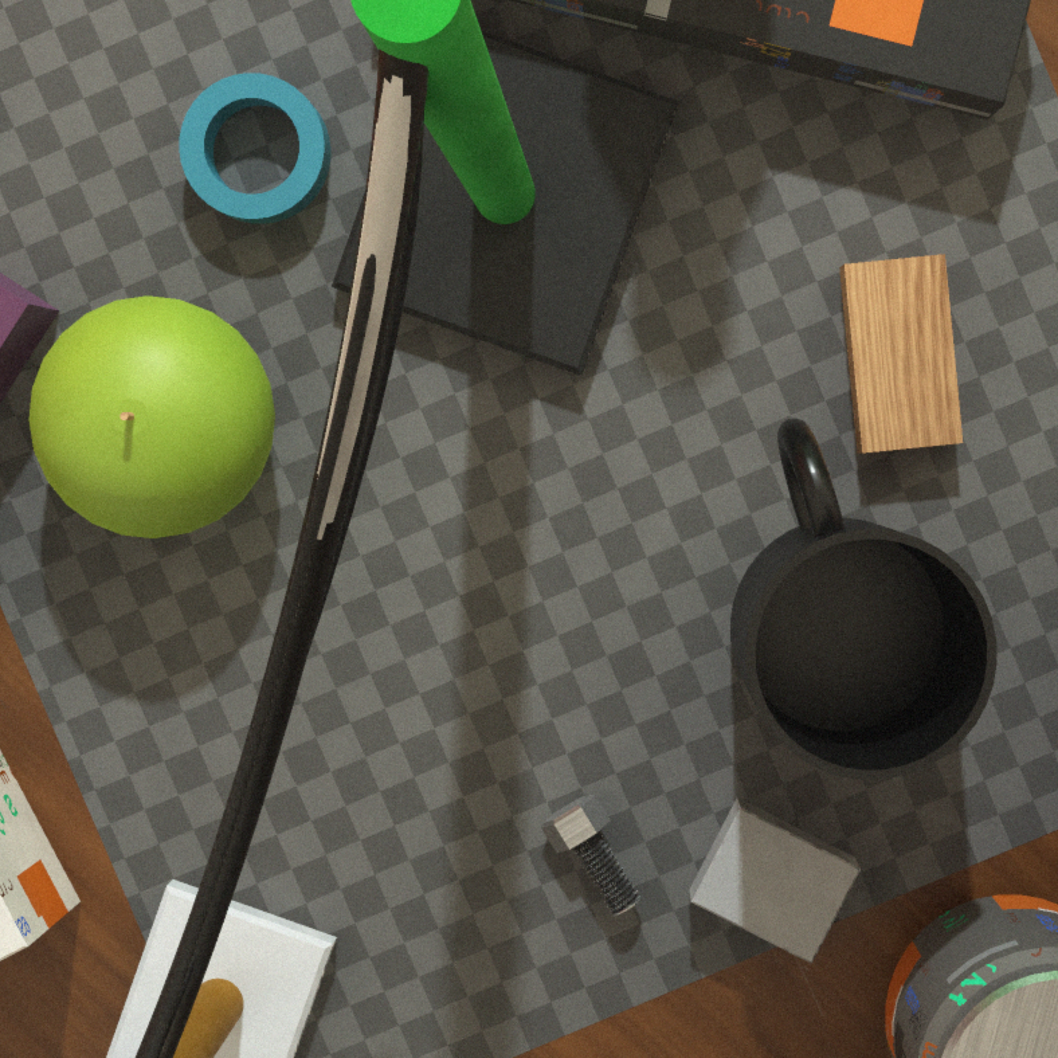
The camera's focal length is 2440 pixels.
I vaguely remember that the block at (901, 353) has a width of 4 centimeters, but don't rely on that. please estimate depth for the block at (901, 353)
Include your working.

True size ~ 3.5 cm
Endpoints: (849, 358), (953, 348)
Size in pixels = sqrt((953 - 849)**2 + (358 - 348)**2) = 104 px
Distance from the camera = focal length * true size / size in pixels = 2440 * 3.5 / 104 = 82.1 cm
